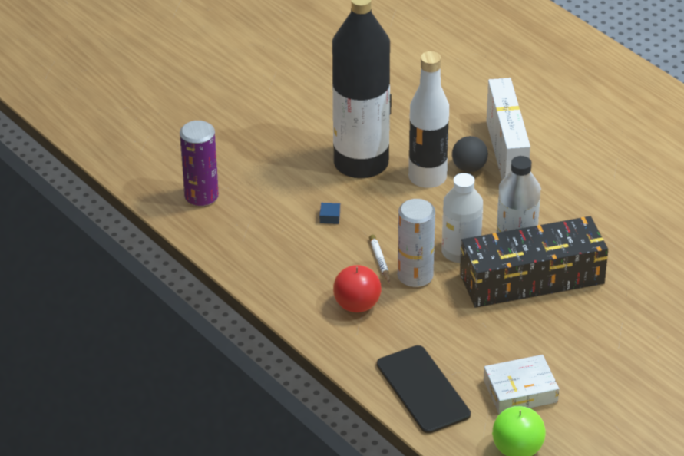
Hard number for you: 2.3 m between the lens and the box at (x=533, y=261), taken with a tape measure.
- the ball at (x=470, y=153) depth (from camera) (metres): 2.5
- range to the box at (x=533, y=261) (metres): 2.3
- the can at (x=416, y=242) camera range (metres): 2.3
